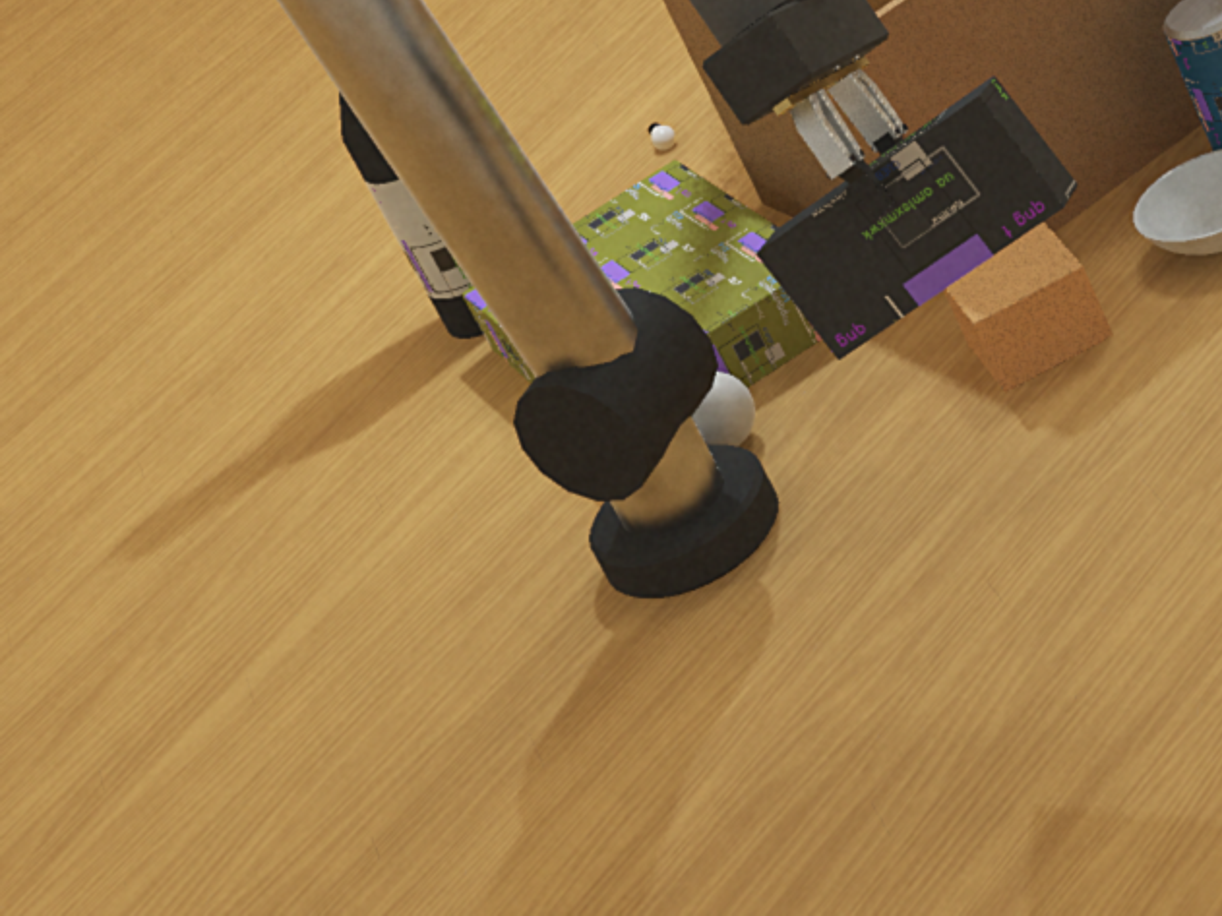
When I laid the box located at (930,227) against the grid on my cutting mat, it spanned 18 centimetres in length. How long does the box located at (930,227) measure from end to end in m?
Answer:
0.18 m
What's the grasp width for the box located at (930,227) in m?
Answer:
Approx. 0.08 m
